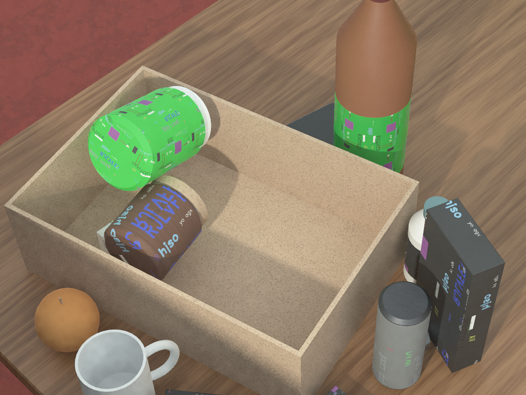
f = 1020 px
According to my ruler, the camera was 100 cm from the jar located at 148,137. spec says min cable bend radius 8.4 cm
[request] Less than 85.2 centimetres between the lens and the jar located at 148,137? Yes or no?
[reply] No.
